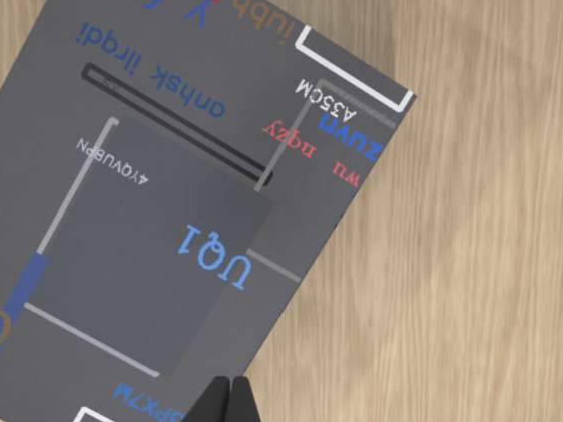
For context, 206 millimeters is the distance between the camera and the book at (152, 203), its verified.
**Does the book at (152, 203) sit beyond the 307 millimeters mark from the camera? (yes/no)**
No.

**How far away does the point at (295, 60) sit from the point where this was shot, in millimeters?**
200

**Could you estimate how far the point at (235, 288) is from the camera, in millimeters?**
211

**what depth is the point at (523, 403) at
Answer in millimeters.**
258

